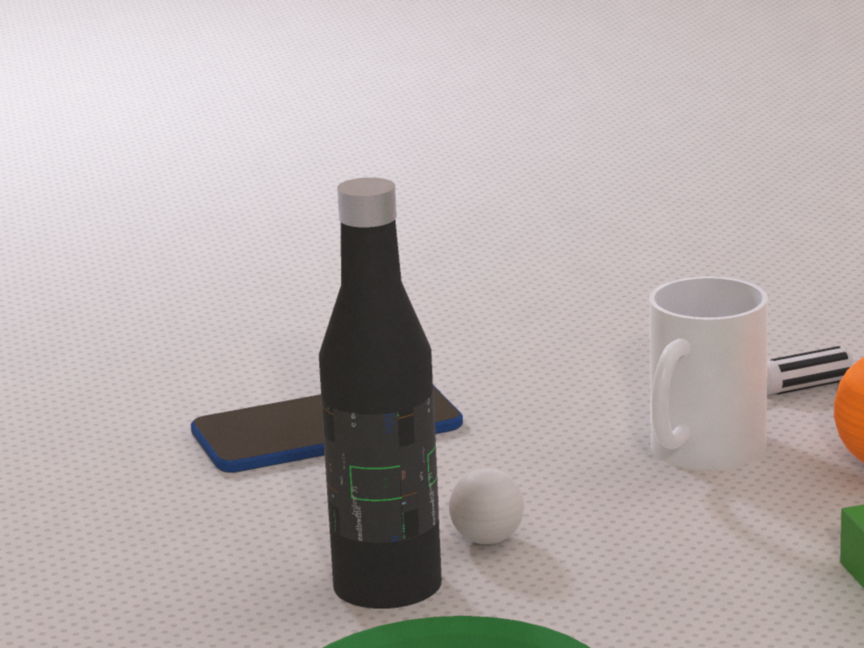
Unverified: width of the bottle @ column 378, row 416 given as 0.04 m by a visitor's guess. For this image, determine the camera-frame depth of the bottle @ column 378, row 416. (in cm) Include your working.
Physical span ≈ 5.9 cm
Opposite edges: (320, 396), (433, 389)
Span in the image = √((433 - 320)² + (396 - 389)²) = 113 px
Focal length ≈ 2580 px
Depth = focal length × physical span / span in the image = 2580 × 5.9 / 113 = 134.7 cm
